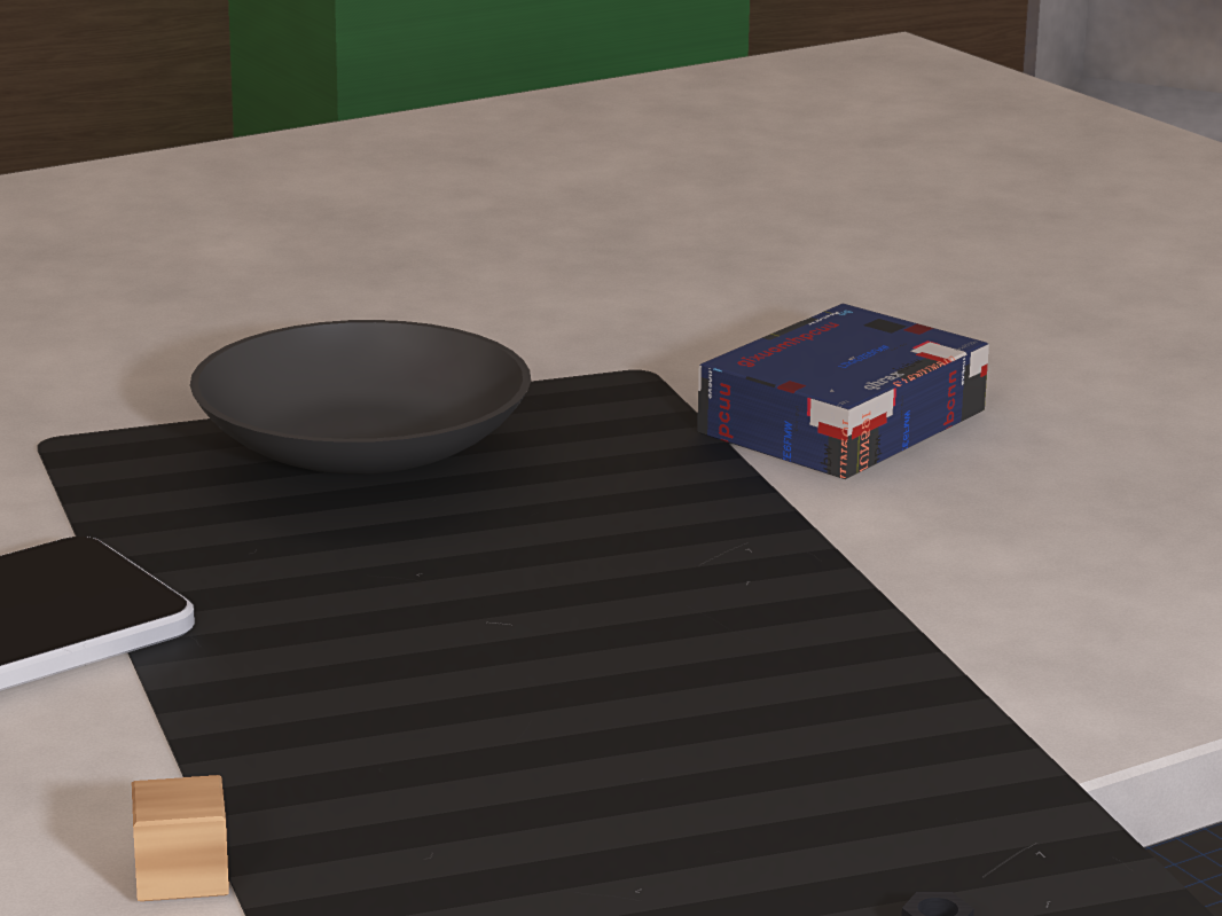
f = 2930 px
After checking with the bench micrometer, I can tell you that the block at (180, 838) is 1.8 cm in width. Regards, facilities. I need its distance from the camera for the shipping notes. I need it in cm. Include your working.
Real size ≈ 1.8 cm (from the question)
Edges: (135, 840), (226, 835)
Size in the image = √((226 - 135)² + (840 - 835)²) = 91 px
Depth = focal length · real size / size in the image = 2930 · 1.8 / 91 = 58.0 cm
